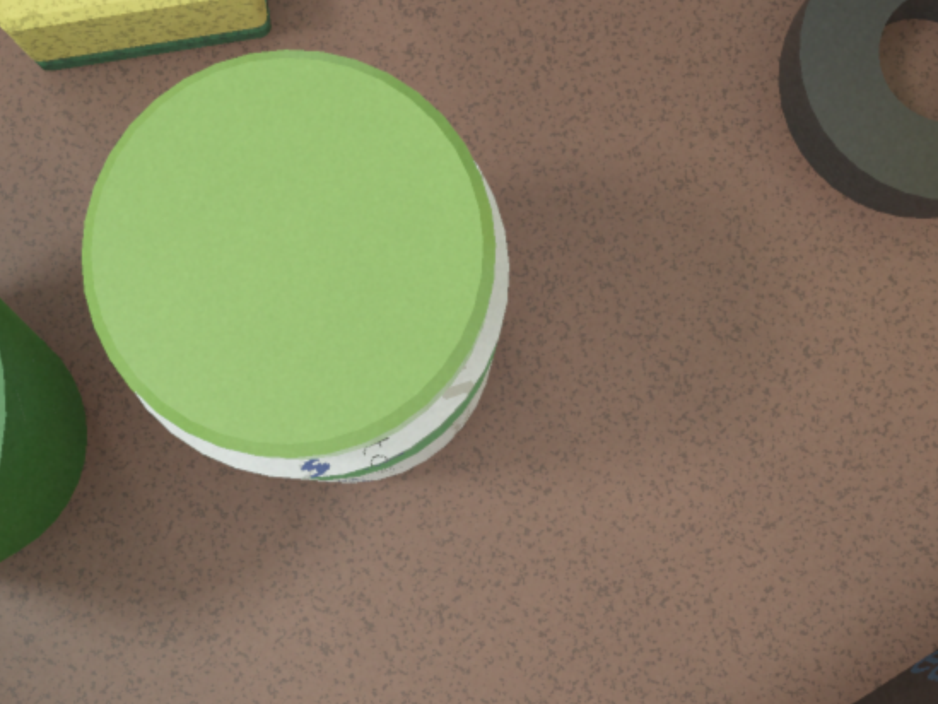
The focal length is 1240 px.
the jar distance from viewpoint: 18.4 centimeters
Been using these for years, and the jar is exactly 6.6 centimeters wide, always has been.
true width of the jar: 6.6 centimeters
